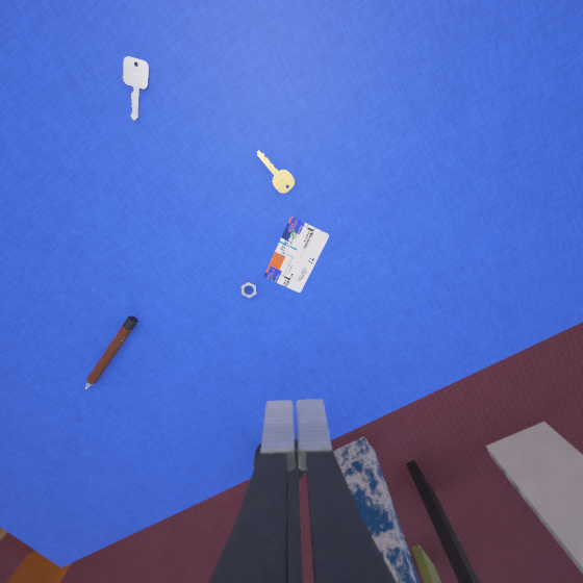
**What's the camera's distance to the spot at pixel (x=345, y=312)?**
Roughly 376 millimetres

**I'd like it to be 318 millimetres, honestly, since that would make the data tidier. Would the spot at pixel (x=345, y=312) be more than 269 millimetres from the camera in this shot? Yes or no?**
Yes

